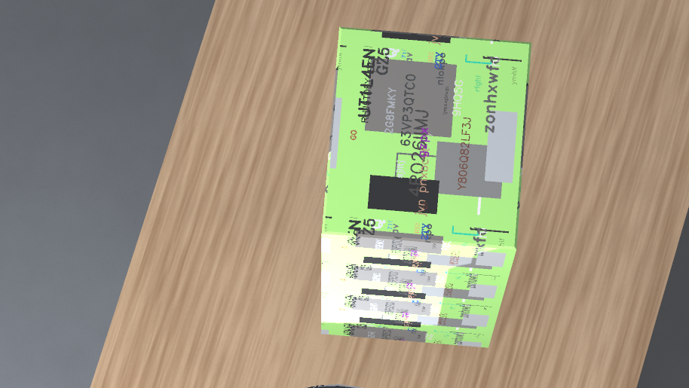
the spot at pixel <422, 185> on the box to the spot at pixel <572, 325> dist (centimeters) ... 21
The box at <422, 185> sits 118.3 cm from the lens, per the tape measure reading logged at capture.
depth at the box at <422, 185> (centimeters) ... 118.3
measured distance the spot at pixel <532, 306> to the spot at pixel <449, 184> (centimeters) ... 20.3
